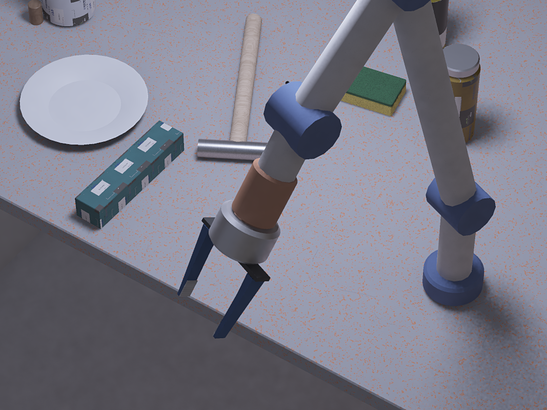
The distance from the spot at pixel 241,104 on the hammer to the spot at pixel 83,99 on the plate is 23 cm.
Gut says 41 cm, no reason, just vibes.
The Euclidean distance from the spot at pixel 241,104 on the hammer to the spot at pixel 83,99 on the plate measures 23 cm.
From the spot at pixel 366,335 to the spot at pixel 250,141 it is 37 cm.
